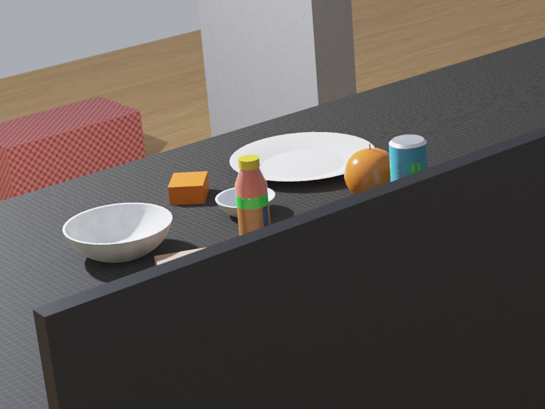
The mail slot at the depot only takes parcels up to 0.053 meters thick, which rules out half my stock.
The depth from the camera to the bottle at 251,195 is 1.86 meters.
